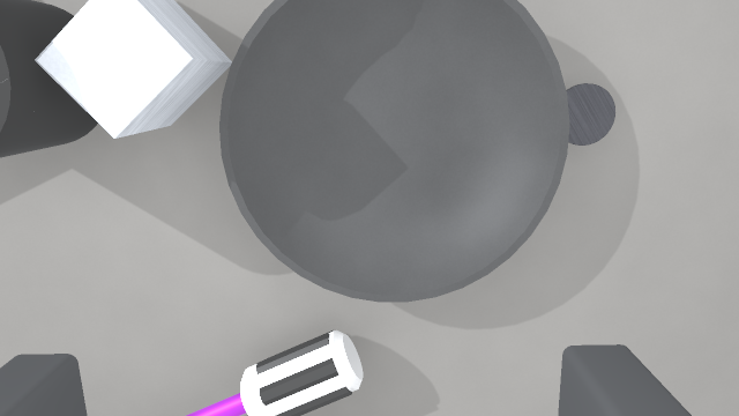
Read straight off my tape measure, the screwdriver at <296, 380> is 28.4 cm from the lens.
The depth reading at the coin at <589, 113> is 28.2 cm.
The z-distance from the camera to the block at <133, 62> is 21.4 cm.
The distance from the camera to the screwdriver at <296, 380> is 28.4 cm.
